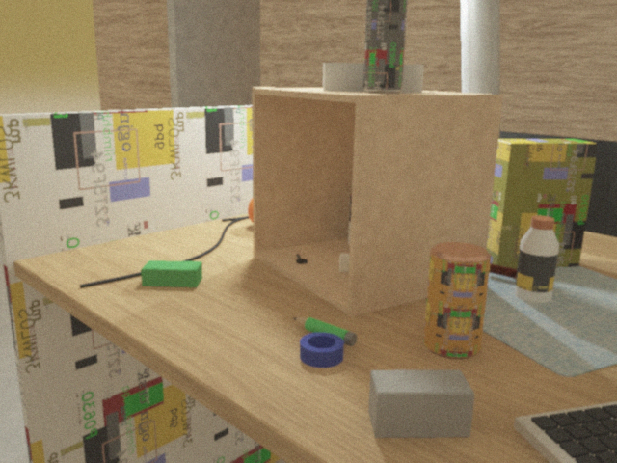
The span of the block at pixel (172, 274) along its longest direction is 89 mm.
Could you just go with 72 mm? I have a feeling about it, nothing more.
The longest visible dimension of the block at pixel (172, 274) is 89 mm.
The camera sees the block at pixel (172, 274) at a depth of 842 mm.
